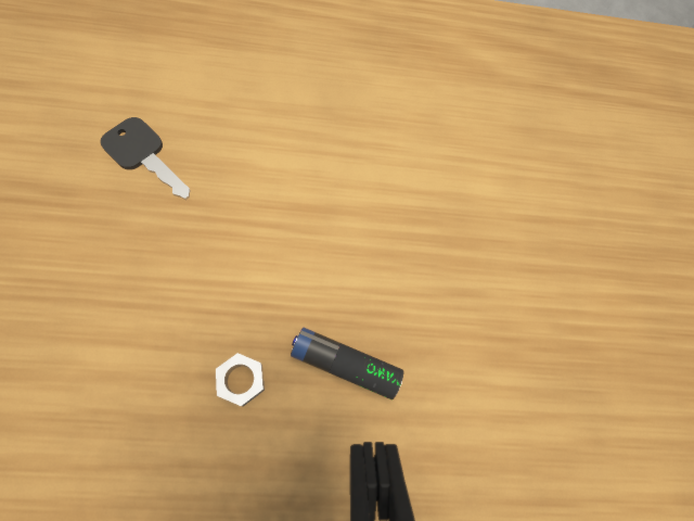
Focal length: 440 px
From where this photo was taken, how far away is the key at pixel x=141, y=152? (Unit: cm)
The camera depth at the key at pixel x=141, y=152 is 22.5cm.
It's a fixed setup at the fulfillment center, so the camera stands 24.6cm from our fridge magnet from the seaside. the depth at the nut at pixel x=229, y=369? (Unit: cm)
The range from the camera to the nut at pixel x=229, y=369 is 19cm.
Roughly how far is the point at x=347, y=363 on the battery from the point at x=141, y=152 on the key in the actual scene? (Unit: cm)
The vector from the point at x=347, y=363 on the battery to the point at x=141, y=152 on the key has a length of 15cm.
